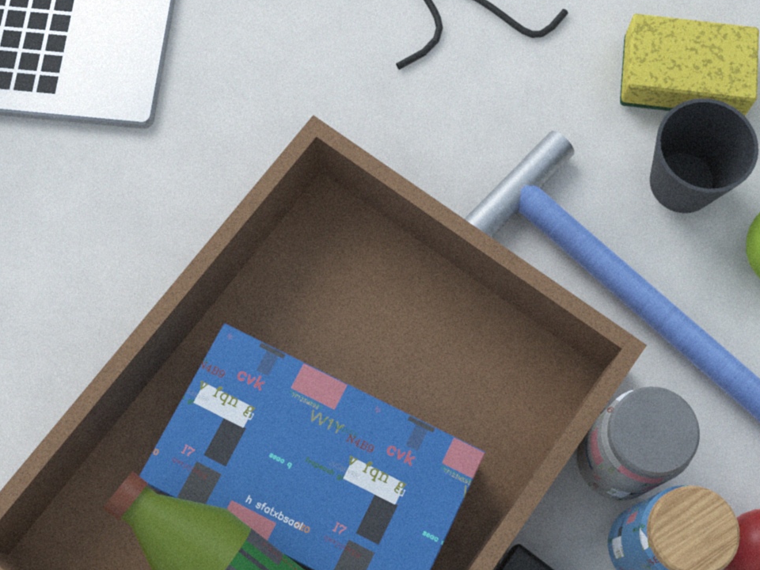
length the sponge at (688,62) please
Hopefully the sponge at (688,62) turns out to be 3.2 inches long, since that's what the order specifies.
close to 4.2 inches

